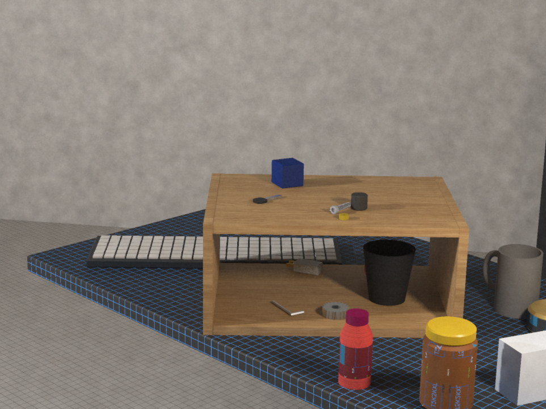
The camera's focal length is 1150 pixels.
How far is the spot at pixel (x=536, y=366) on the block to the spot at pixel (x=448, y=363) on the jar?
About 0.13 metres, straight-line.
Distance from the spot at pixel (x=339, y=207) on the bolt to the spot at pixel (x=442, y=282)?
That's roughly 0.22 metres.
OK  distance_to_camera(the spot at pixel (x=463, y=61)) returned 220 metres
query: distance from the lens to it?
Roughly 4.29 metres. The 220 metres figure must have the wrong number or unit.
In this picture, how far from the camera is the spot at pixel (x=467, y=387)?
1.45 metres from the camera.
